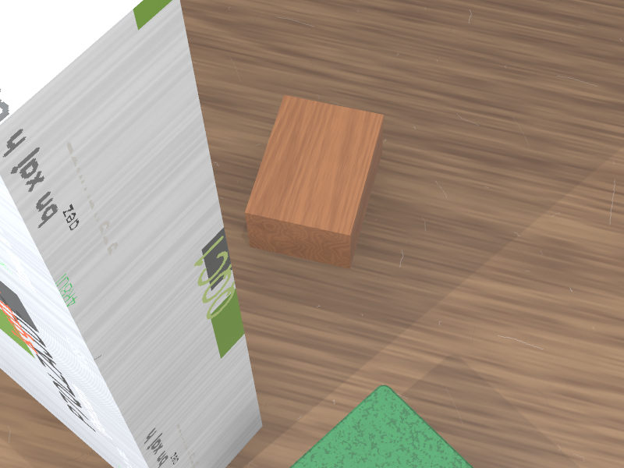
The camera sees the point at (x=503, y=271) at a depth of 536 millimetres.
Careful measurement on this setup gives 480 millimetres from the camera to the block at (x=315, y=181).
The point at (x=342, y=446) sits 421 millimetres from the camera.
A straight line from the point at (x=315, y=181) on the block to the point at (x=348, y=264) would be 40 millimetres long.
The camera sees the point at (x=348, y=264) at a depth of 490 millimetres.
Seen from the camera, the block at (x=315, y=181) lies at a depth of 480 millimetres.
